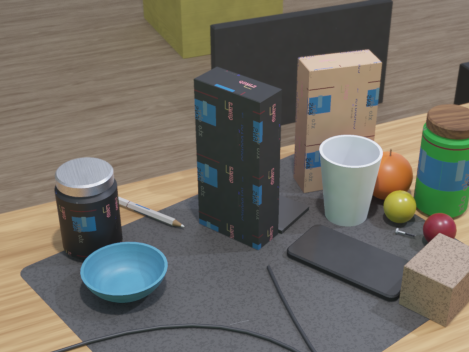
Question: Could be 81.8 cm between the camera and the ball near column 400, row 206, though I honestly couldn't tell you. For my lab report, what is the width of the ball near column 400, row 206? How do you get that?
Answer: Distance: about 99.2 cm
Edge pixels: (383, 206), (416, 206)
Size in pixels = 416 - 383 = 33 px
Focal length: about 820 px
True size = distance * size in pixels / focal length = 99.2 * 33 / 820 = 4.0 cm
